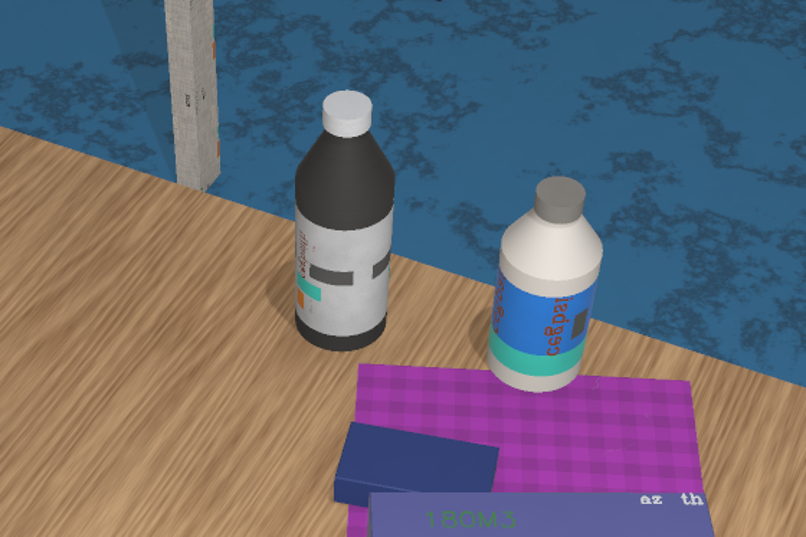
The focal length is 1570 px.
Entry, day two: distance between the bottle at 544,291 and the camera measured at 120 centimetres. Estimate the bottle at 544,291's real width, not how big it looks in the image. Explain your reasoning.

Depth ≈ 120.0 cm (your figure)
Opposite edges: (496, 275), (593, 292)
Size in the image = √((593 − 496)² + (292 − 275)²) = 98 px
Actual size = depth × size in the image / focal length = 120.0 × 98 / 1570 = 7.5 cm
